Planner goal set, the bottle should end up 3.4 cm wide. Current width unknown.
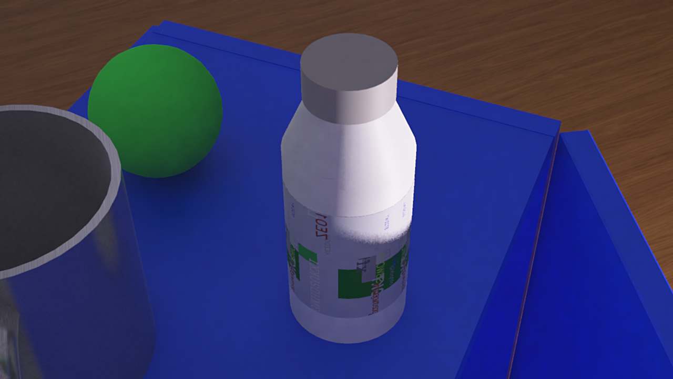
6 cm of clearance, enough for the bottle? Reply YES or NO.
YES
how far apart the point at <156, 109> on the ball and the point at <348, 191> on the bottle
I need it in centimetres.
11.5 cm
